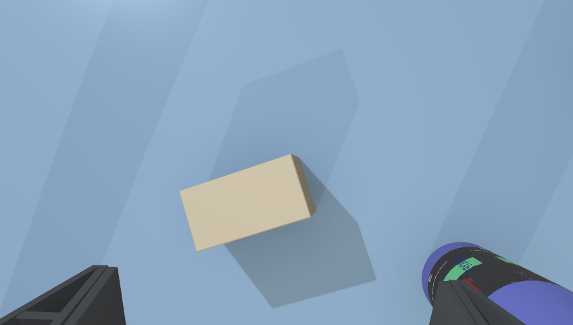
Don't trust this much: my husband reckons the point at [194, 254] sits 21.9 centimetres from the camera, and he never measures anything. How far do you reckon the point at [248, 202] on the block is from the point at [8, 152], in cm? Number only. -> 19.3
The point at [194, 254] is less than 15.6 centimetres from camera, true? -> No.
